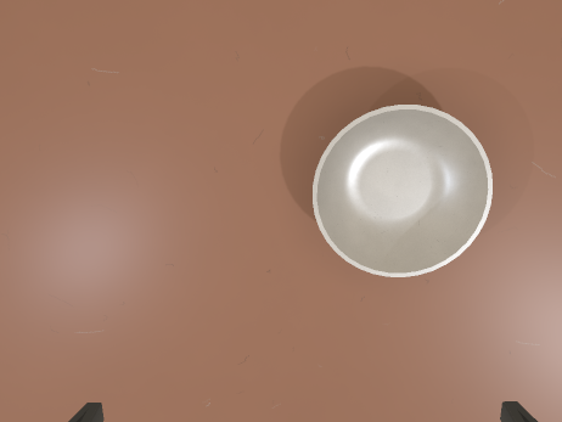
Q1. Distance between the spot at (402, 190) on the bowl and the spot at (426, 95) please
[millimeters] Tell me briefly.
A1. It comes to 66 mm.

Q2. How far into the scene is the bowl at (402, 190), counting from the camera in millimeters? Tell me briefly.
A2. I'd say 365 mm.

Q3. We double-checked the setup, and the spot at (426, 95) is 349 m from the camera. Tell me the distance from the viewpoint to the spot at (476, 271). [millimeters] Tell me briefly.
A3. The depth is 384 mm.

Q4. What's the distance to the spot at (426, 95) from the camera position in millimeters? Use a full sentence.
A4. It looks closer to 349 mm, so I'd double-check that 349 m.

